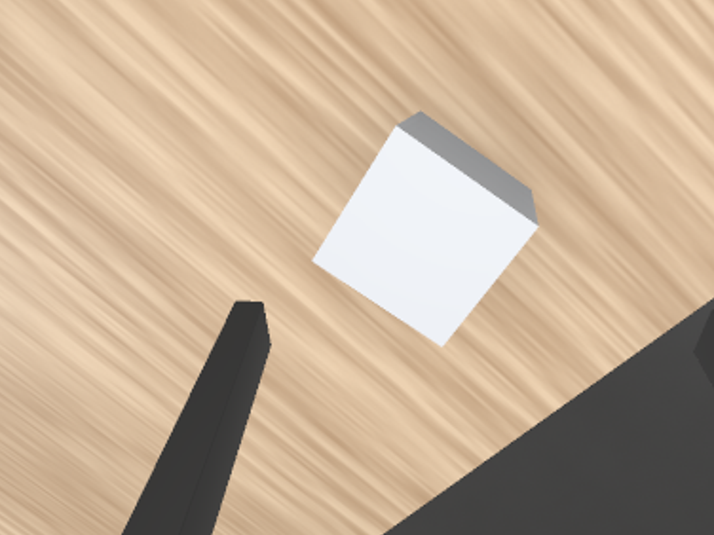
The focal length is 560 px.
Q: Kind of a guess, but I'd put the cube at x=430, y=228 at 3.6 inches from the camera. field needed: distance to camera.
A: About 5.2 inches.
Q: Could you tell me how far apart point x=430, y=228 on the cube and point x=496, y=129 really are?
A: About 1.8 inches.
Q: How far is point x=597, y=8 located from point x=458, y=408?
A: About 5.2 inches.
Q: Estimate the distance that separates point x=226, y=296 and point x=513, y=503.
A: About 5.1 inches.
